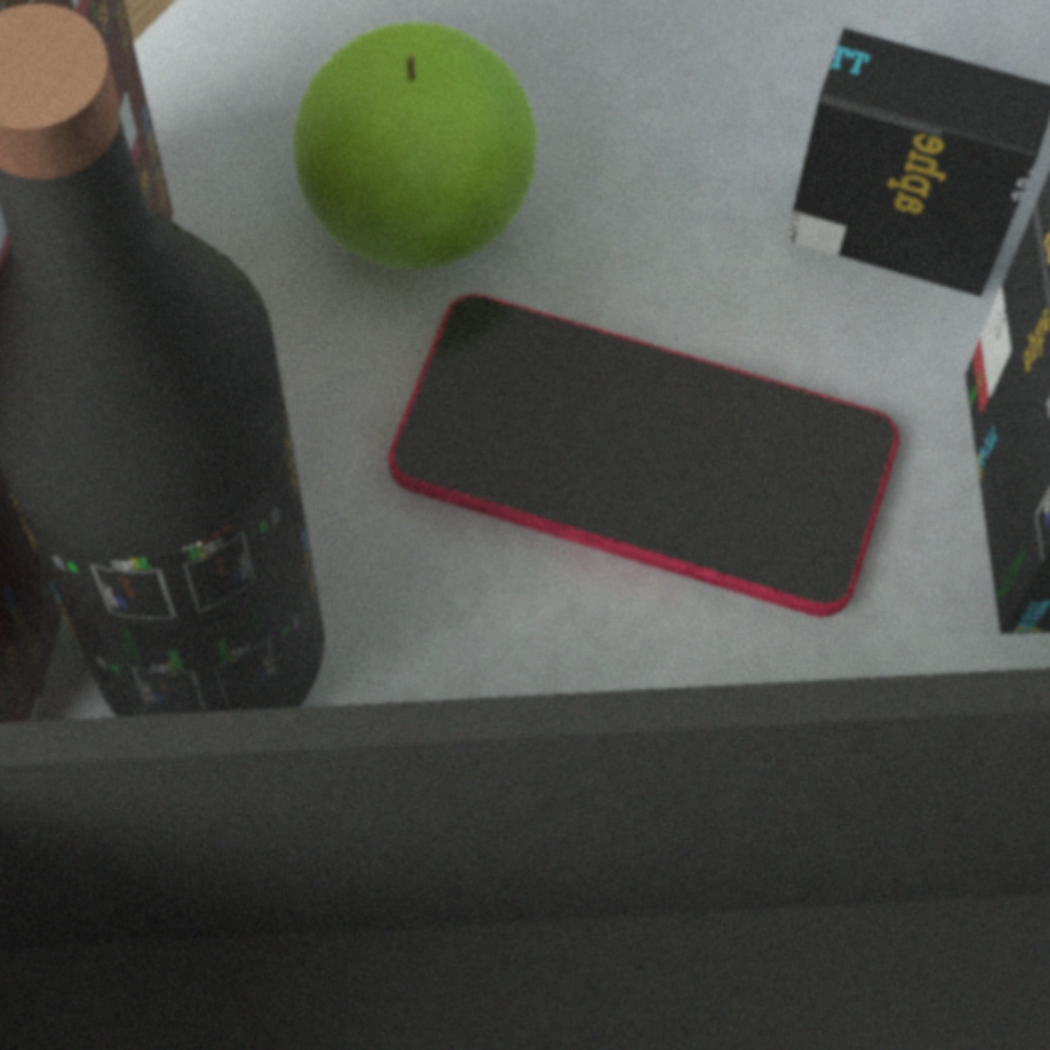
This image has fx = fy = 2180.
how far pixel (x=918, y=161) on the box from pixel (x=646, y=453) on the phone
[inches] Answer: About 5 inches.
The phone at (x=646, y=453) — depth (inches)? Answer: About 28.3 inches.
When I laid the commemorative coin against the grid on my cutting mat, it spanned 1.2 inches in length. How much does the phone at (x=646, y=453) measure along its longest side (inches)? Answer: About 6.2 inches.
